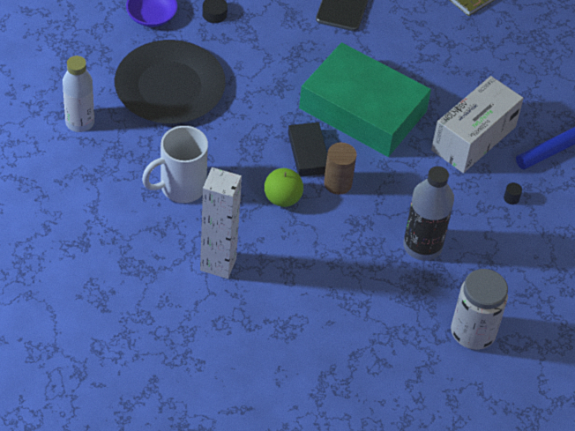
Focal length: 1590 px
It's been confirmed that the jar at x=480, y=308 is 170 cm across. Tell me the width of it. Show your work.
170 cm can't be right, so I'll go by the picture.
Depth ≈ 226.4 cm
Opposite edges: (457, 302), (502, 315)
Span in the image = sqrt((502 - 457)^2 + (315 - 302)^2) = 47 px
True span = depth * span in the image / focal length = 226.4 * 47 / 1590 = 6.7 cm
